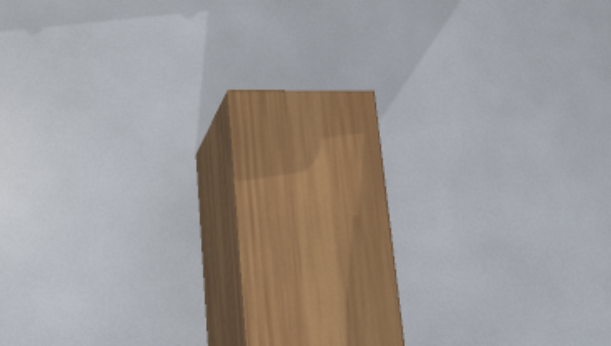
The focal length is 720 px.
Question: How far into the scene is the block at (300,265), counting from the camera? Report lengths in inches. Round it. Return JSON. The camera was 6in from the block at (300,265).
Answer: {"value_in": 6}

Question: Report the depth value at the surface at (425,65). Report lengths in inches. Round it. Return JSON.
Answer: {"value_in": 9}

